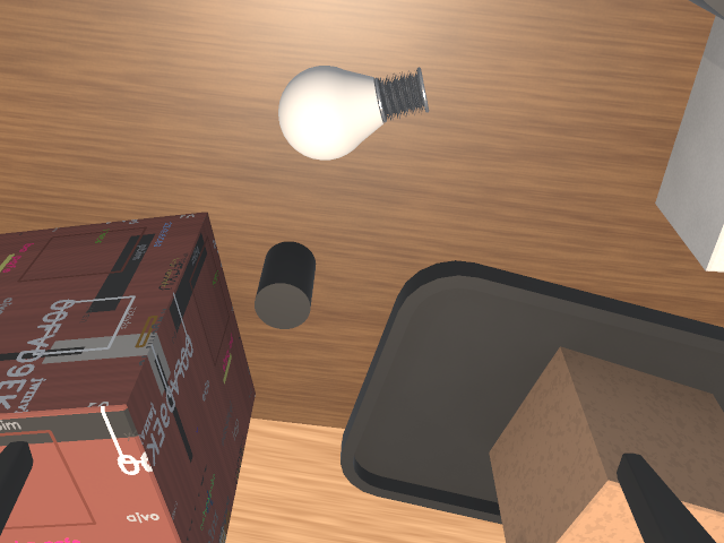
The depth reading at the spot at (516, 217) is 24.8 cm.
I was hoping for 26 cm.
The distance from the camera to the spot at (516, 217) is 24.8 cm.
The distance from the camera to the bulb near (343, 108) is 20.1 cm.
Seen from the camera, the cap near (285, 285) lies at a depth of 23.1 cm.
